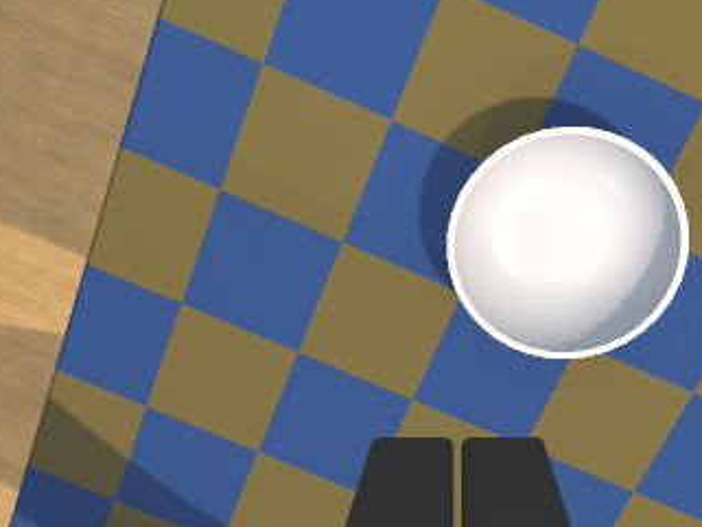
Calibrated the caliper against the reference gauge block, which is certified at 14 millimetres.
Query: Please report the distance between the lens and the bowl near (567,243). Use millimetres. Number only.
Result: 409
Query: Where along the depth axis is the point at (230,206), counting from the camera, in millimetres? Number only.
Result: 430
